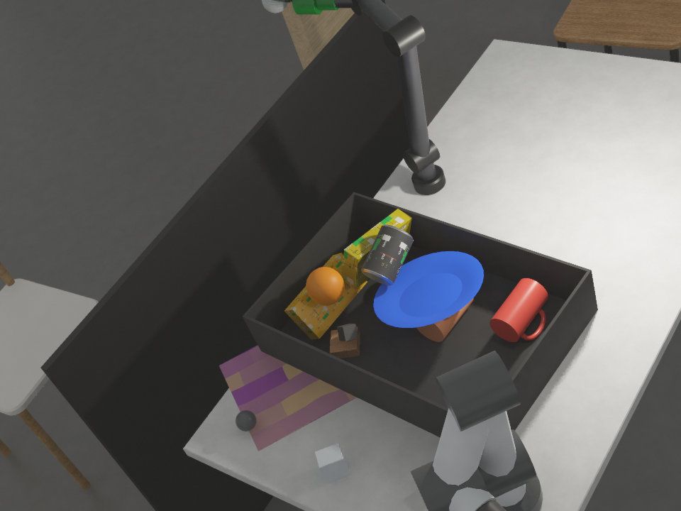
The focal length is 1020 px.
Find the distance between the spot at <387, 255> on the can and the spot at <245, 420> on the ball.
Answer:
about 0.44 m
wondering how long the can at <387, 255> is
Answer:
about 0.12 m
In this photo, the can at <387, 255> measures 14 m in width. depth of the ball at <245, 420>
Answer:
about 2.06 m
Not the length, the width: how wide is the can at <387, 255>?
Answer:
I think there's been a mix-up: it looks like 0.07 m, not 14 m.
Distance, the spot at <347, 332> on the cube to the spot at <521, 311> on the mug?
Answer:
about 0.36 m
